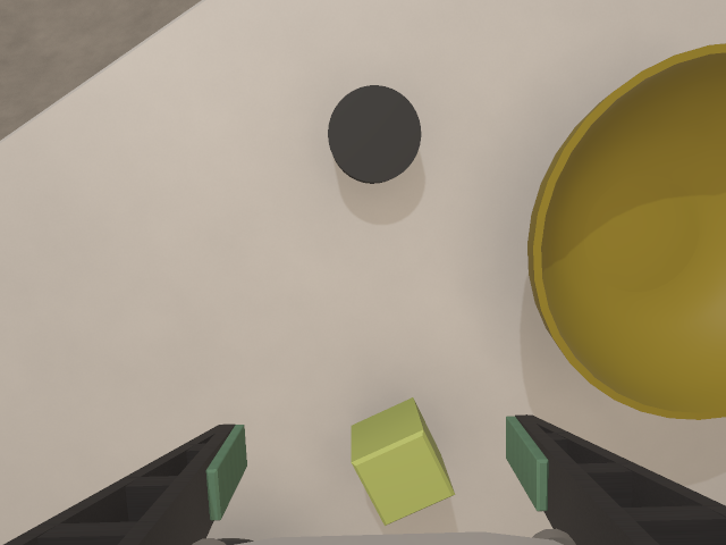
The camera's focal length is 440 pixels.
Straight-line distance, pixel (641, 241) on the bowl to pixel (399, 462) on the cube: 15 cm.
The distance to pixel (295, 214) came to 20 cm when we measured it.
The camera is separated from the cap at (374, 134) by 18 cm.
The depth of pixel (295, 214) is 20 cm.
